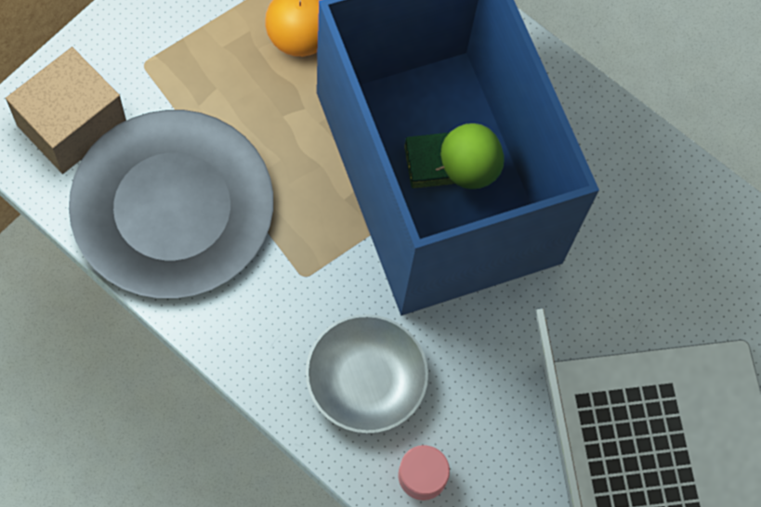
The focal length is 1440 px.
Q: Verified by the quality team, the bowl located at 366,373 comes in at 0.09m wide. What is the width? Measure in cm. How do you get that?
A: Real size = 9.0 cm (as stated)
No estimate is needed, so the answer is 9.0 cm.
